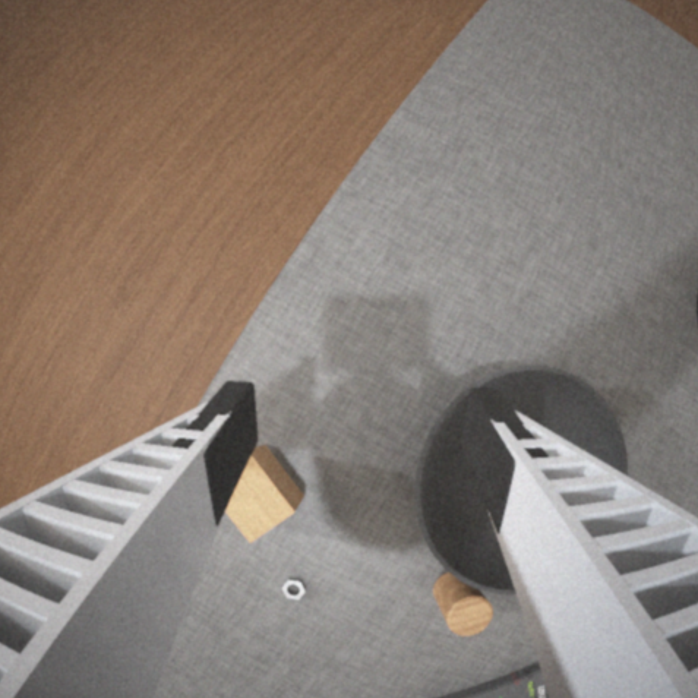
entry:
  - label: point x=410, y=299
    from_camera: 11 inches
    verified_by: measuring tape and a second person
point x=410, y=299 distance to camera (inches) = 11
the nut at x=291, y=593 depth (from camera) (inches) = 10
